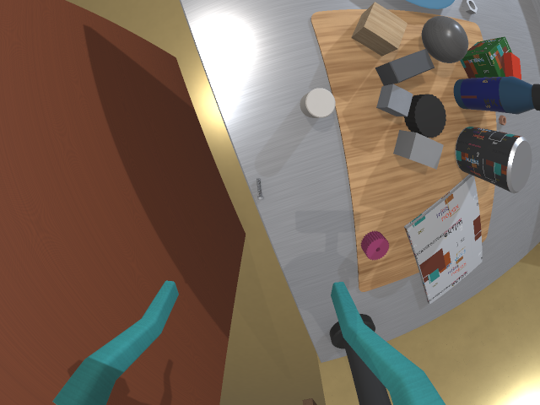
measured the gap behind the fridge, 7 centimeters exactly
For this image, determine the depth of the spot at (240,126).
~25.3 centimeters
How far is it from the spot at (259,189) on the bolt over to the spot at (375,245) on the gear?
~17.4 centimeters
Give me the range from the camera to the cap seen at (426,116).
~21.9 centimeters
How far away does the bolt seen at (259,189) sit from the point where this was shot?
~27.4 centimeters
